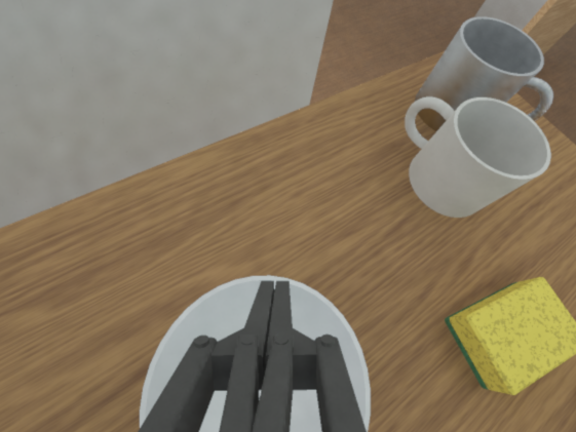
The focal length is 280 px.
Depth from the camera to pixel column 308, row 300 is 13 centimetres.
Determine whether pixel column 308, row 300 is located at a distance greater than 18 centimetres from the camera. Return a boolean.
false
